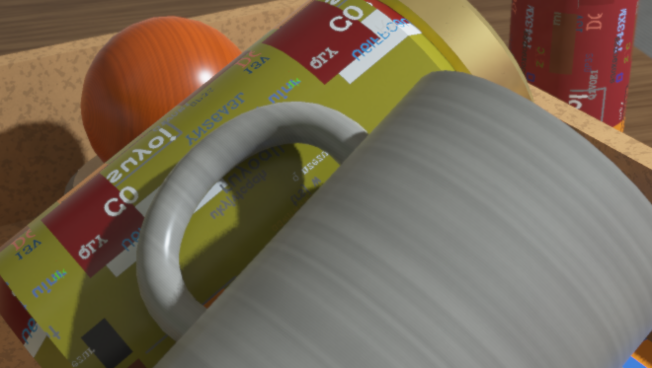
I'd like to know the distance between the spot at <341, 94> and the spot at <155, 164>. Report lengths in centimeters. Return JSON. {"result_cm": 4.9}
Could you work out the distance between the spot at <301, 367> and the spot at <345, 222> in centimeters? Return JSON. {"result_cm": 3.1}
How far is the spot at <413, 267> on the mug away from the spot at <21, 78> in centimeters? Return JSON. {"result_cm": 29.6}
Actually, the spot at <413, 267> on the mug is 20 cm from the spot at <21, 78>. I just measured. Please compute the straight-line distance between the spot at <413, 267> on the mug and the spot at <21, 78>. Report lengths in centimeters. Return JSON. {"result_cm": 20}
